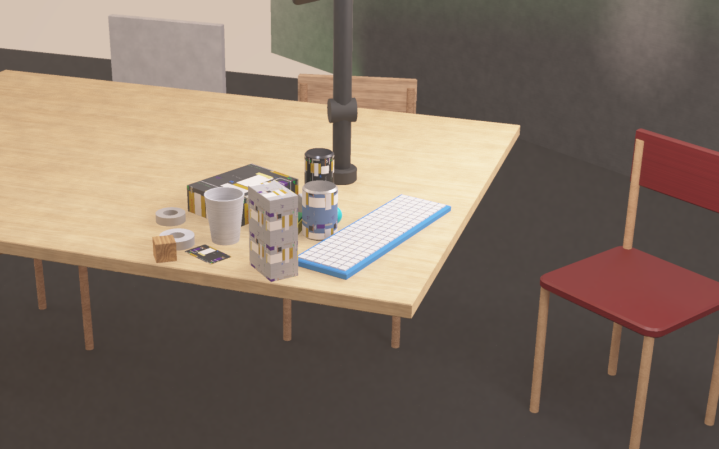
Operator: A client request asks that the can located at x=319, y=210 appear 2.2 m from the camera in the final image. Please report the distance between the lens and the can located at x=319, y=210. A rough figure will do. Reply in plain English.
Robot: Its depth is about 2.3 m.
